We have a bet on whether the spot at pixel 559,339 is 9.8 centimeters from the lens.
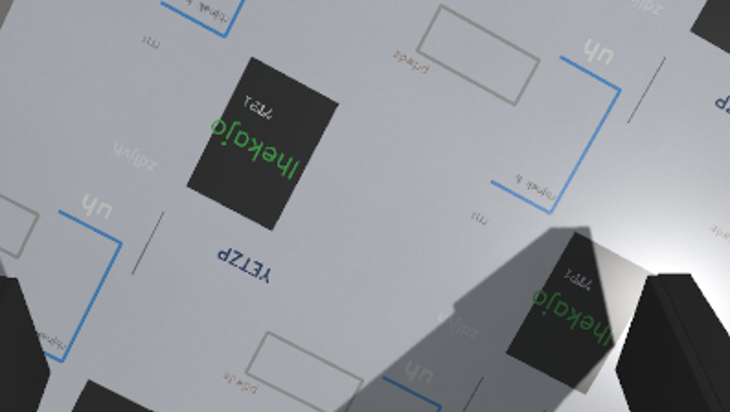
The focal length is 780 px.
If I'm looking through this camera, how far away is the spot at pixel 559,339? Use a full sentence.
The distance from the camera to the spot at pixel 559,339 is 13.1 centimeters.
